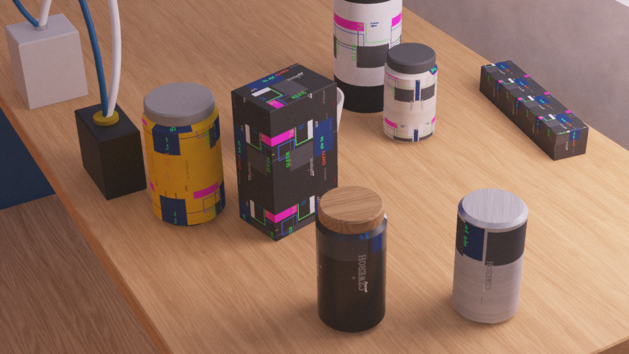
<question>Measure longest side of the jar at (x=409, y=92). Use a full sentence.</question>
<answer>The span of the jar at (x=409, y=92) along its longest direction is 12 cm.</answer>
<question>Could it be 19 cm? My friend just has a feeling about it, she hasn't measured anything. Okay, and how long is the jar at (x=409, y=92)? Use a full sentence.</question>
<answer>Along its longest axis, the jar at (x=409, y=92) measures 12 cm.</answer>
